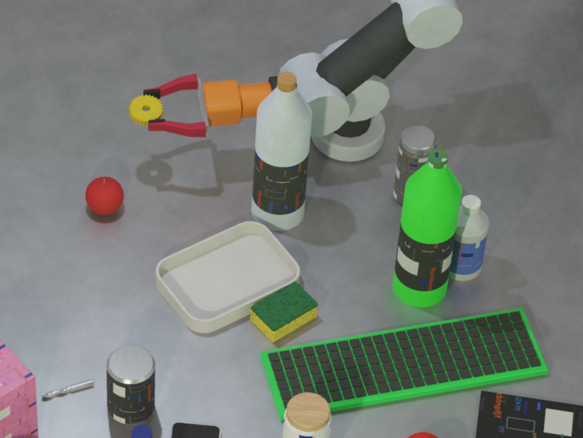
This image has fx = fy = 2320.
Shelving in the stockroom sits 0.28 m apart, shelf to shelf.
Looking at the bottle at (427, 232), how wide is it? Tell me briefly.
About 0.09 m across.
